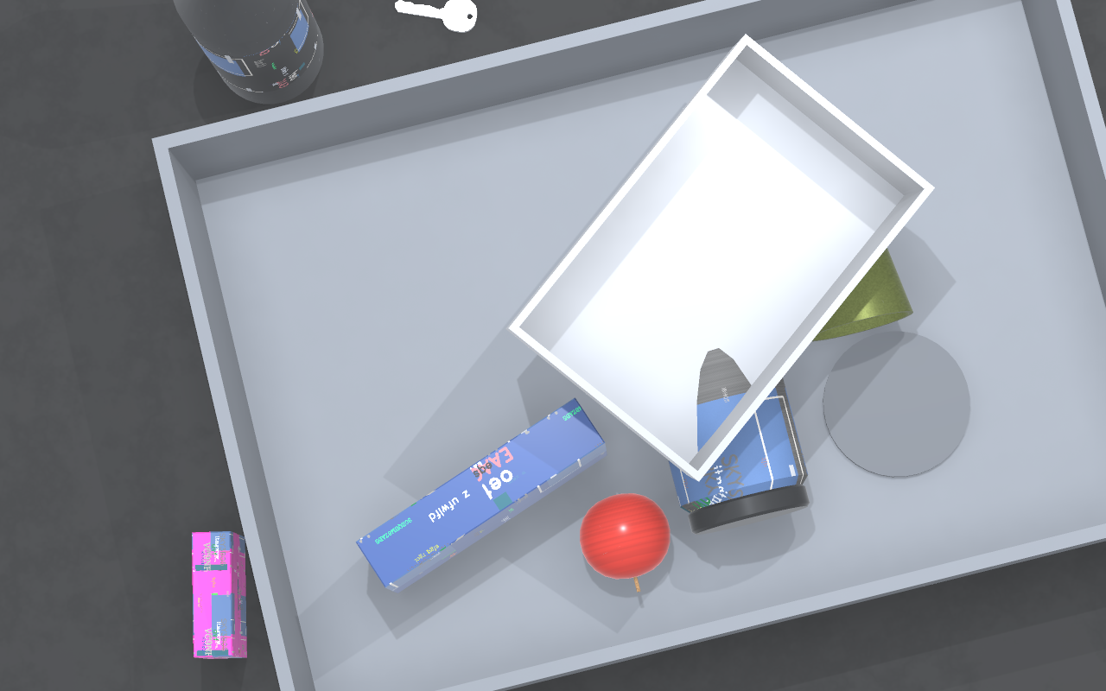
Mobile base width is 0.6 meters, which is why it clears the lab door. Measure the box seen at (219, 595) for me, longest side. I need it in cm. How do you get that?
Distance ~ 190.7 cm
Edges: (218, 531), (220, 658)
Size in pixels = sqrt((220 - 218)**2 + (658 - 531)**2) = 127 px
Focal length ~ 2910 px
Physical size = distance * size in pixels / focal length = 190.7 * 127 / 2910 = 8.3 cm
